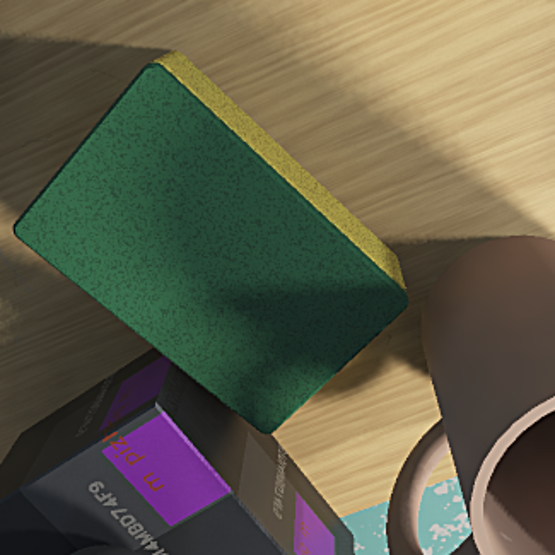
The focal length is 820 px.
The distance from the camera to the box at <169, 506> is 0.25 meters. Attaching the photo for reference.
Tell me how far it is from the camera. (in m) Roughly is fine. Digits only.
0.25
